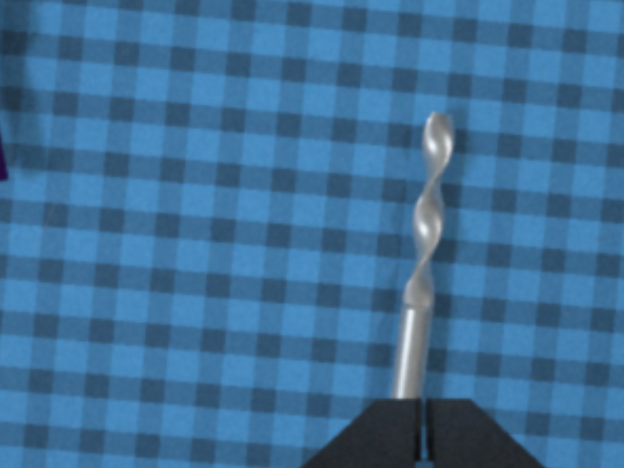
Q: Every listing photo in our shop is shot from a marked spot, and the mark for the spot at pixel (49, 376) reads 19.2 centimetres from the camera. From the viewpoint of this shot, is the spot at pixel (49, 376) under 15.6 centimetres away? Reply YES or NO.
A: NO
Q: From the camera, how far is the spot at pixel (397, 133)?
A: 17.6 centimetres
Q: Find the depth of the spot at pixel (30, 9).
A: 18.1 centimetres
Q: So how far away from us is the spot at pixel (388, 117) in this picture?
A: 17.6 centimetres
